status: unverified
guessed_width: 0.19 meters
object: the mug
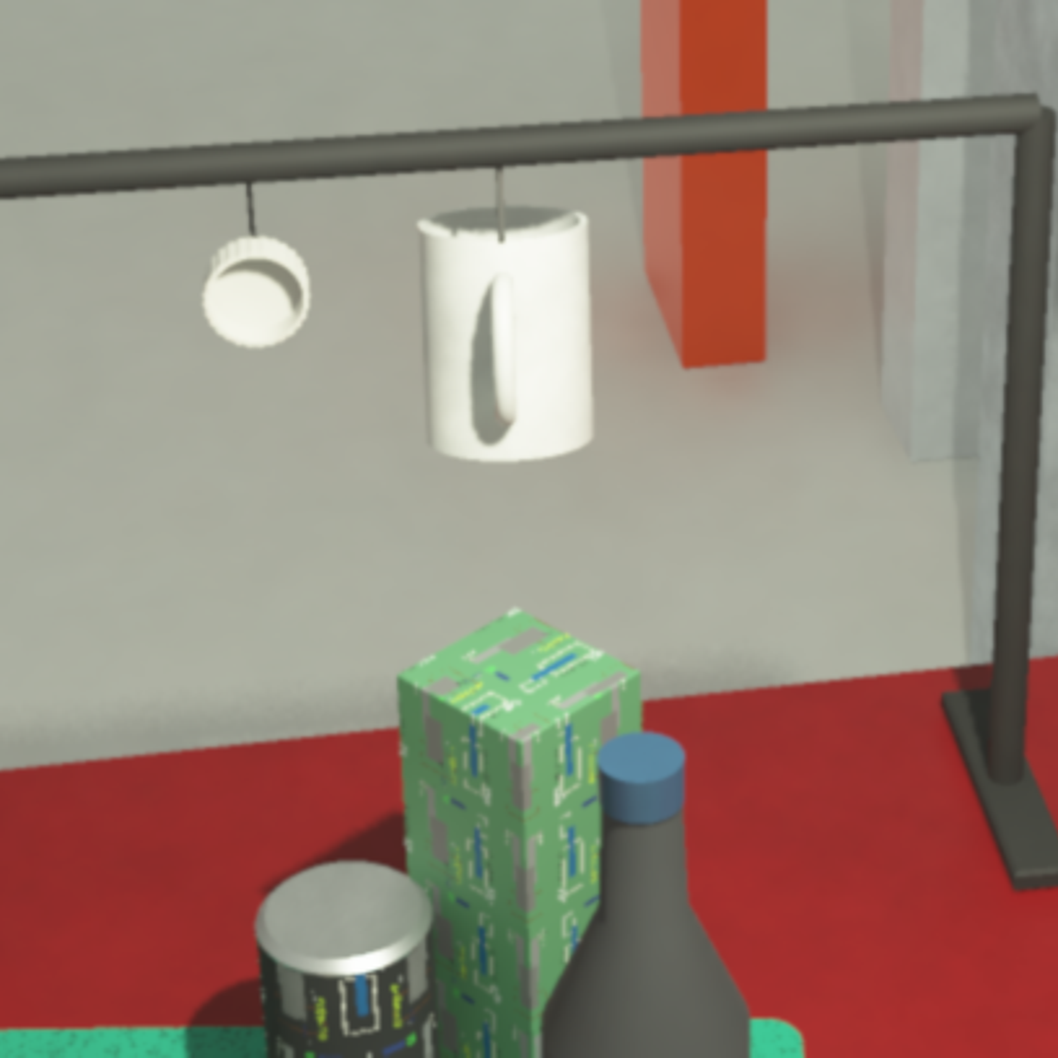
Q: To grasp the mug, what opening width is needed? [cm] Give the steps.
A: Distance ≈ 137.7 cm
Opposite edges: (423, 334), (589, 329)
Size in the image = √((589 − 423)² + (334 − 329)²) = 166 px
Focal length ≈ 3010 px
Physical size = distance × size in the image / focal length = 137.7 × 166 / 3010 = 7.6 cm
